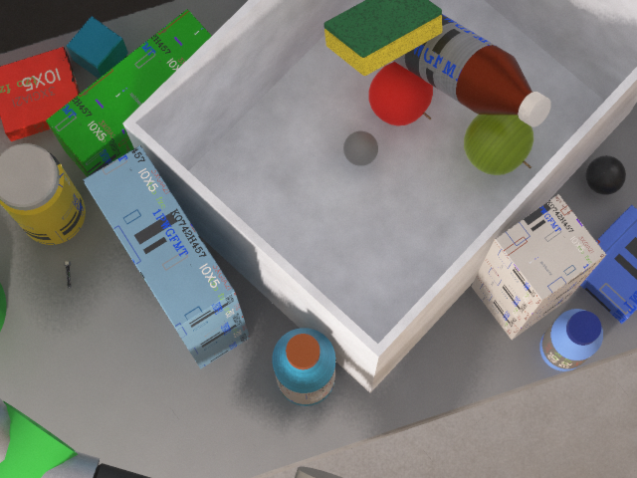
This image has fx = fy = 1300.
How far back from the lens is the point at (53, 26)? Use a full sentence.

The camera sees the point at (53, 26) at a depth of 1710 millimetres.

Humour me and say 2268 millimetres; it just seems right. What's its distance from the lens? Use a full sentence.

The depth at the point at (53, 26) is 1710 millimetres.

